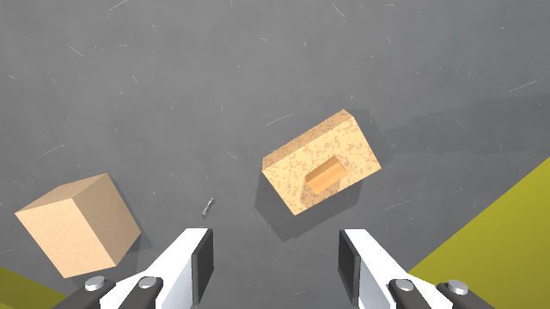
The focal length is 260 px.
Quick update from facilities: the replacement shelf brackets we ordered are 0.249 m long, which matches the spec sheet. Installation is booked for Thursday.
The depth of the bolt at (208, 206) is 0.382 m.
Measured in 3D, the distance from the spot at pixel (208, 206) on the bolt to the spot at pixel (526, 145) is 0.462 m.
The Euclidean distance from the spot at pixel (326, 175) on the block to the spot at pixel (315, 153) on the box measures 0.03 m.
